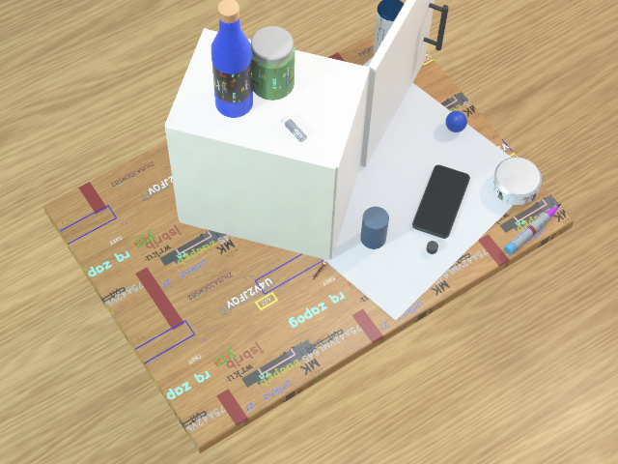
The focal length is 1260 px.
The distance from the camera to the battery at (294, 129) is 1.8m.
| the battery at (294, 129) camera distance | 1.8m. |
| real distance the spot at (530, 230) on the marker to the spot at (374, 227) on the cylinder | 0.3m. |
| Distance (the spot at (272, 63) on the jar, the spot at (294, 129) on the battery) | 0.1m. |
